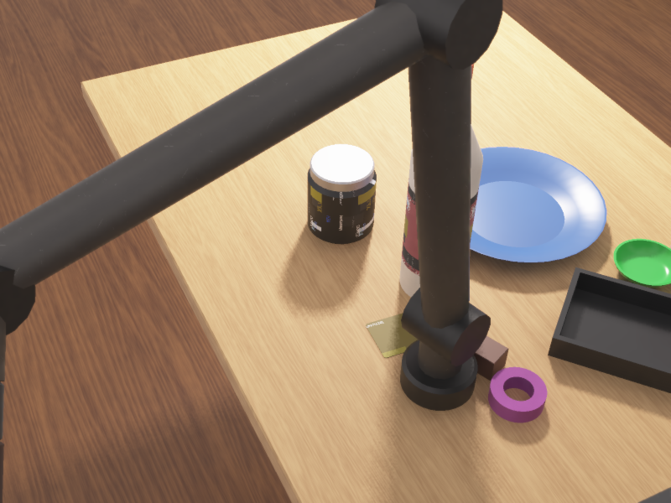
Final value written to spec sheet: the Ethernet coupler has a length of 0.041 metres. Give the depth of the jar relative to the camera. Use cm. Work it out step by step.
Physical span ≈ 12.0 cm
Edges: (341, 144), (341, 243)
Apparent span = 243 − 144 = 99 px
Focal length ≈ 940 px
Distance = focal length × physical span / apparent span = 940 × 12.0 / 99 = 113.9 cm
